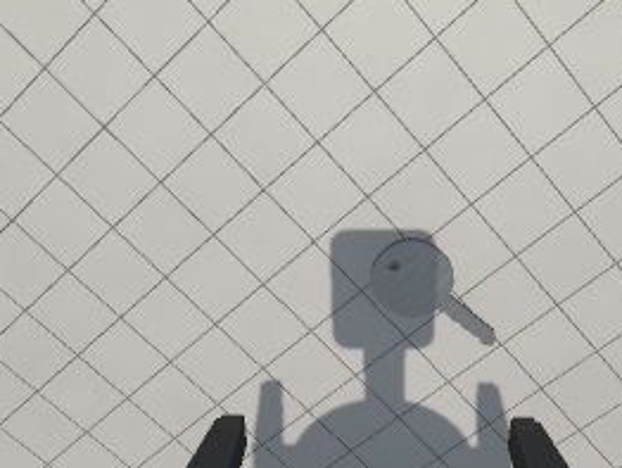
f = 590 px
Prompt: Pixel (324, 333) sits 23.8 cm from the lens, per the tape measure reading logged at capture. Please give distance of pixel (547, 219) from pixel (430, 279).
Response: approx. 4.8 cm

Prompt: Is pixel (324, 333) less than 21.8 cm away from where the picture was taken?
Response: no

